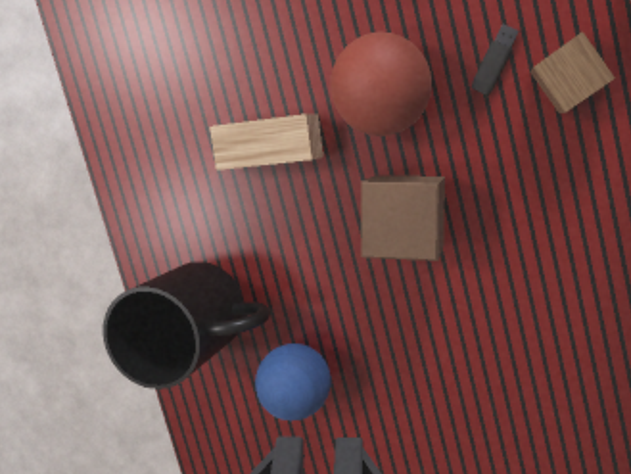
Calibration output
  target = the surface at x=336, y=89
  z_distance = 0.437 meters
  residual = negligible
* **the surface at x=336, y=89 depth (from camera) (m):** 0.437
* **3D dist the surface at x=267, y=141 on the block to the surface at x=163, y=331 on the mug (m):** 0.214
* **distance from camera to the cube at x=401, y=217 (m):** 0.446
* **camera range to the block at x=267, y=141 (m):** 0.492
